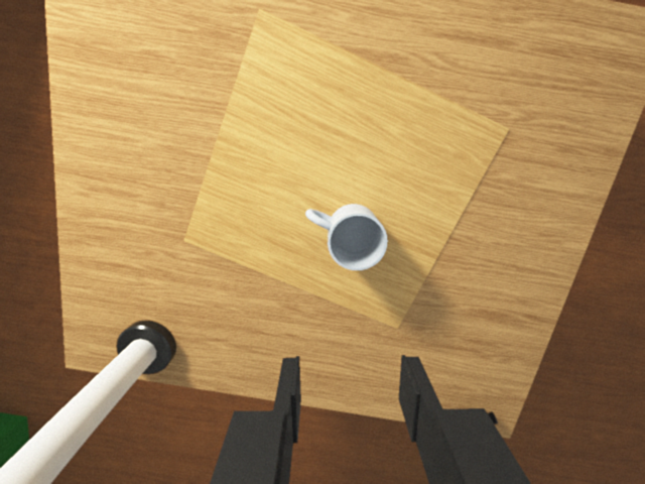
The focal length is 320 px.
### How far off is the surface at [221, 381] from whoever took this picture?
Depth: 545 millimetres.

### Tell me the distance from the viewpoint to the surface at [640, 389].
Around 1383 millimetres.

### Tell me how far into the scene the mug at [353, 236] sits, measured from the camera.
Roughly 466 millimetres from the viewpoint.

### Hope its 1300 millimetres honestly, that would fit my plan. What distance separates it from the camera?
I'd estimate 466 millimetres.

